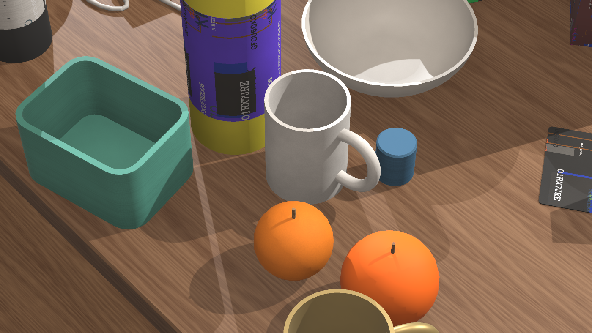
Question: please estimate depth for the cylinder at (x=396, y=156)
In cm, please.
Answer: 94.3 cm

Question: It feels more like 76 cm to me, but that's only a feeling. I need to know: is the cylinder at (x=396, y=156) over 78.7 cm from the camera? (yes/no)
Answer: yes

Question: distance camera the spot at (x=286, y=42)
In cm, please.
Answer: 108 cm

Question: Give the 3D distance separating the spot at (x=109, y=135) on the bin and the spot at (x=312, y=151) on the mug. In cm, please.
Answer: 19.1 cm

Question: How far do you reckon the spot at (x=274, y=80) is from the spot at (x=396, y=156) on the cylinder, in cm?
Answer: 11.2 cm

